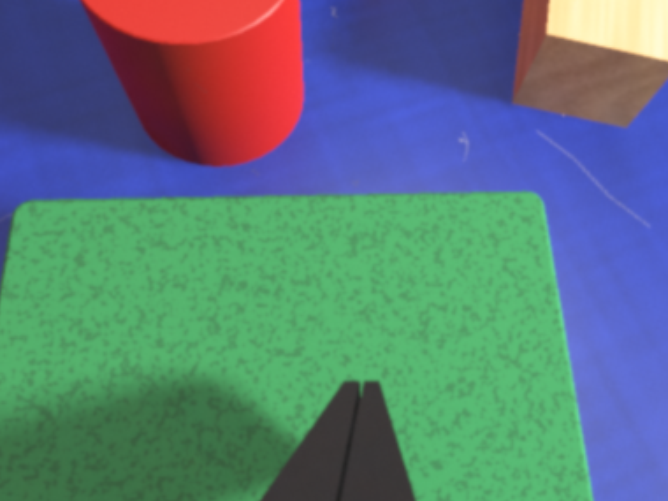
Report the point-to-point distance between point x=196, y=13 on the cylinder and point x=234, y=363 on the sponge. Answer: Estimated: 2.6 inches.
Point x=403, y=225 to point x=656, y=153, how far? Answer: Looks like 3.4 inches.
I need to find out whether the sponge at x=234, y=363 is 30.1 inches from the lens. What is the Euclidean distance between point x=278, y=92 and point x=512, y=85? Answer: About 2.8 inches apart.
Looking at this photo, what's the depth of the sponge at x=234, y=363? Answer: It's roughly 4.9 inches from the lens.
